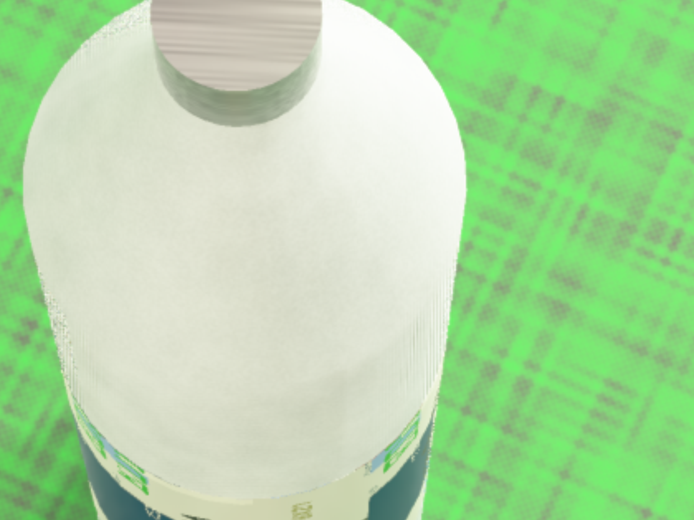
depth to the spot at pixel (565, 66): 86.1 cm
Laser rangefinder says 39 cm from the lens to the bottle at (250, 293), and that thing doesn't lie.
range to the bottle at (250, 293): 39 cm
